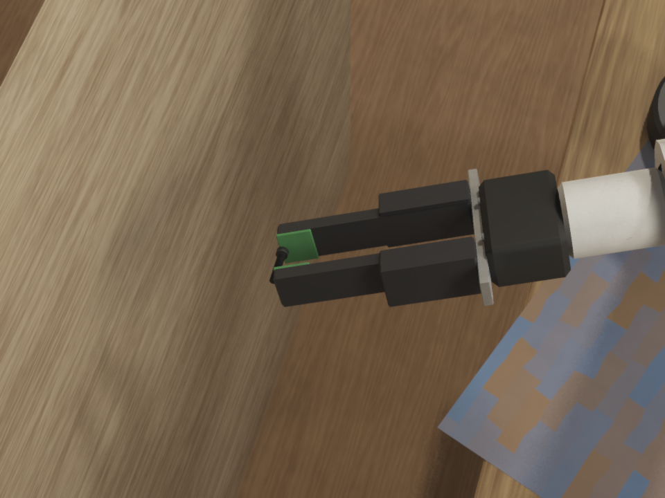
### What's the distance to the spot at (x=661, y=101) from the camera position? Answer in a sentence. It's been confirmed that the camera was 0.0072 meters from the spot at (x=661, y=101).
That 0.0072 meters doesn't fit this picture. I'd estimate 1.182 meters.

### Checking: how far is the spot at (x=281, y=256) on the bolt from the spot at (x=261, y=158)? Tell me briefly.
approx 0.528 meters

